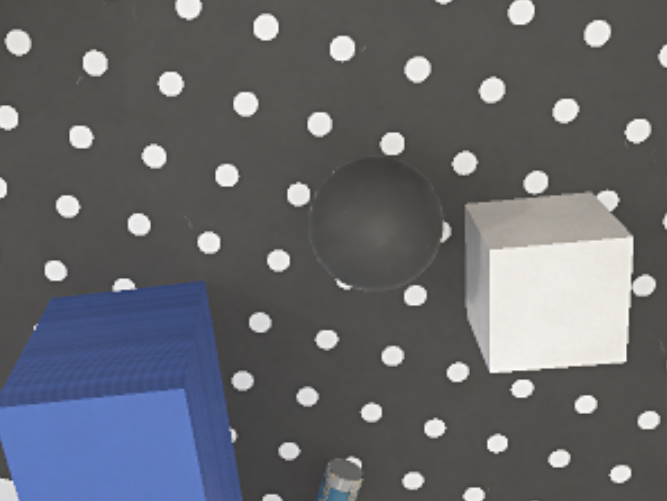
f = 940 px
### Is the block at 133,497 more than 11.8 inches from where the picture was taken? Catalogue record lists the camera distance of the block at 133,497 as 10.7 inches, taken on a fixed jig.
No.

